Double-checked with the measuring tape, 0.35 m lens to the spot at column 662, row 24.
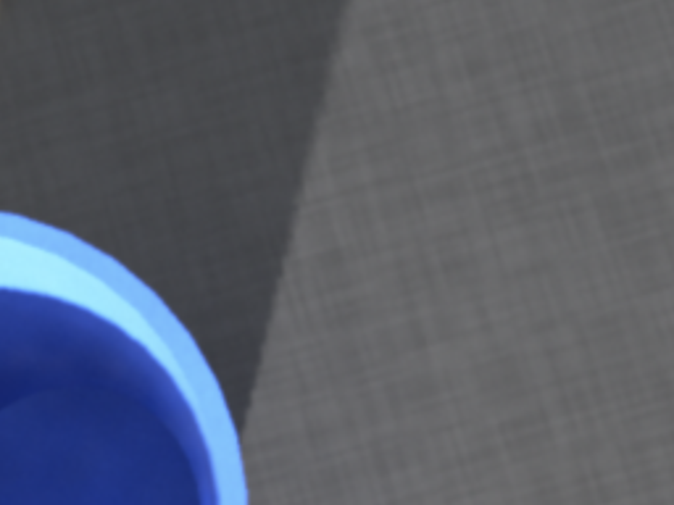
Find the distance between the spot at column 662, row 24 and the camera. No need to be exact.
0.35 m
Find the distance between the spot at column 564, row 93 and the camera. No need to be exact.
0.35 m
